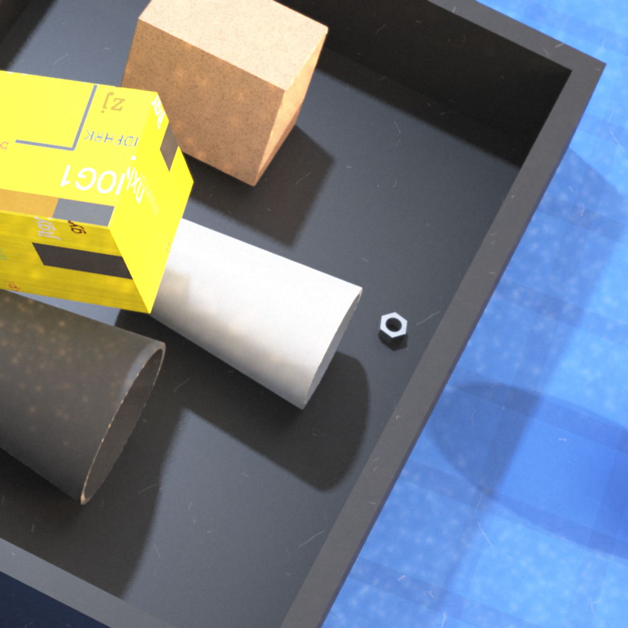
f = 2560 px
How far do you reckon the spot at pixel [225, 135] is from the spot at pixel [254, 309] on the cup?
Approx. 0.119 m

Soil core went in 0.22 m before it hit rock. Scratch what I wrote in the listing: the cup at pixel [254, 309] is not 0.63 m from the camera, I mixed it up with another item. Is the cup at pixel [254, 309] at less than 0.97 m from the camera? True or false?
False

